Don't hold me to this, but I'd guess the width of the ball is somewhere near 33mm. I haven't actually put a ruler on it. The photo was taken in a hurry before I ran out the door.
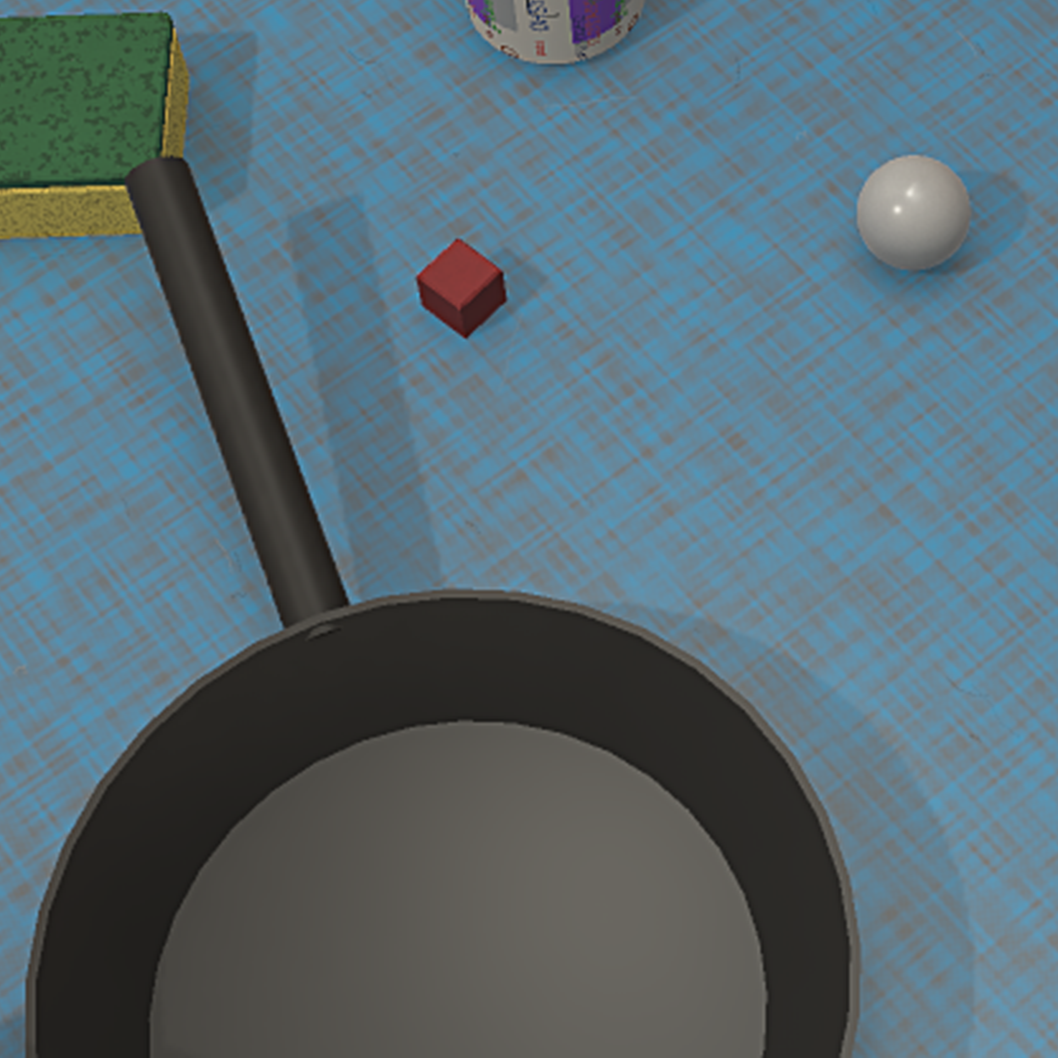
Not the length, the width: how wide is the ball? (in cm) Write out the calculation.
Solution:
Distance from the camera ≈ 87.4 cm
Edges: (858, 212), (970, 212)
Size in the image = 970 − 858 = 112 px
Focal length ≈ 2540 px
Actual size = distance from the camera × size in the image ÷ focal length = 87.4 × 112 ÷ 2540 = 3.9 cm
